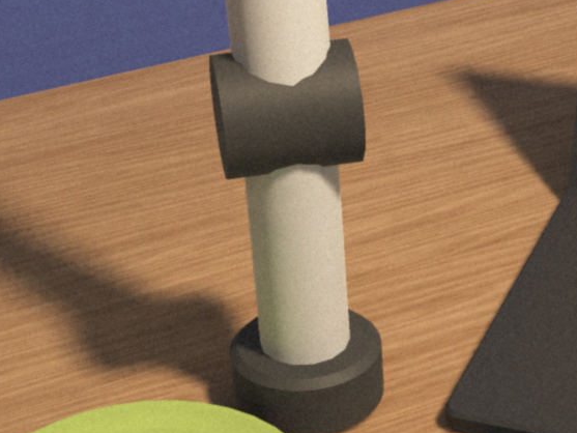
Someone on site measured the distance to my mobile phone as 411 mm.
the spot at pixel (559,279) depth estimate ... 871 mm
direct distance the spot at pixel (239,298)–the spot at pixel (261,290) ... 131 mm
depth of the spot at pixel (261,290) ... 771 mm
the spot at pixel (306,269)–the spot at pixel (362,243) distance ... 193 mm
